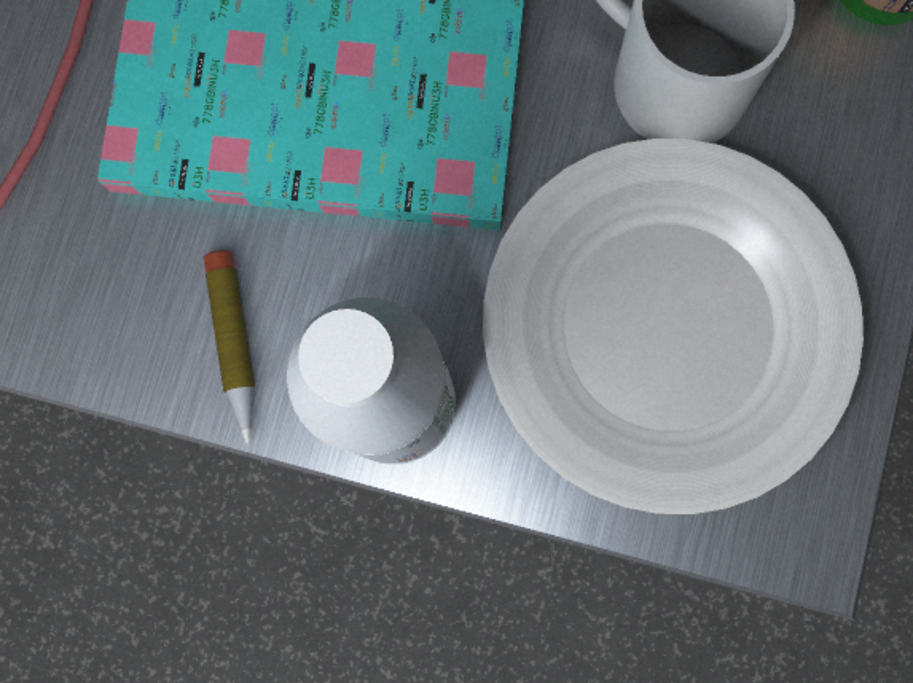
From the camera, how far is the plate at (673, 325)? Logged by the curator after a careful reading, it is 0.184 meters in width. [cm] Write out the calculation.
Real span ≈ 18.4 cm (your figure)
Endpoints: (483, 326), (862, 326)
Span in pixels = 862 - 483 = 379 px
Focal length ≈ 1170 px
Distance from the camera = focal length * real span / span in pixels = 1170 * 18.4 / 379 = 56.8 cm
